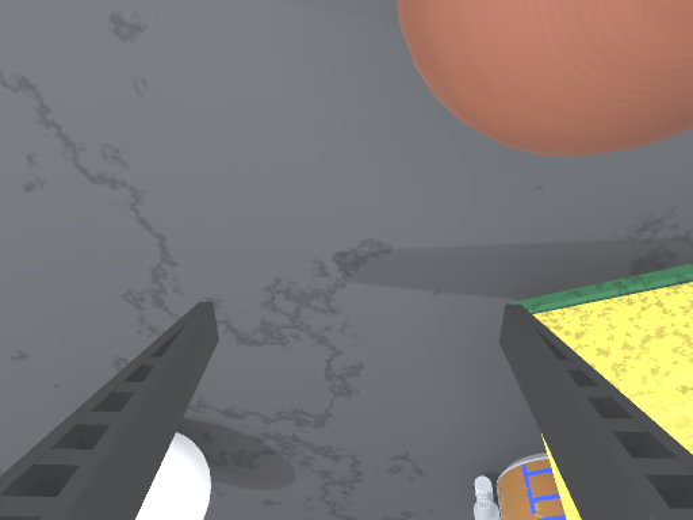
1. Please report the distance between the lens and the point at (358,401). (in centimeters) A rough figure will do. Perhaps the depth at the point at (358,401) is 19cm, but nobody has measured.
18cm
